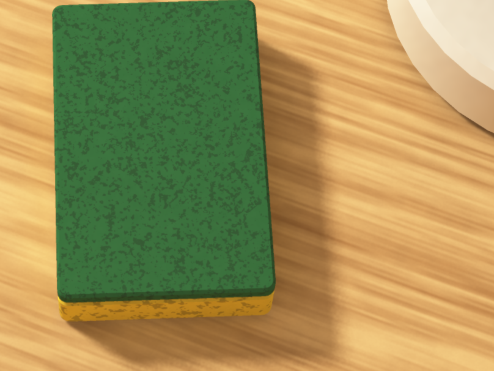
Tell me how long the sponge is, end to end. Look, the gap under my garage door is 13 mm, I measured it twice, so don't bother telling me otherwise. approximately 112 mm
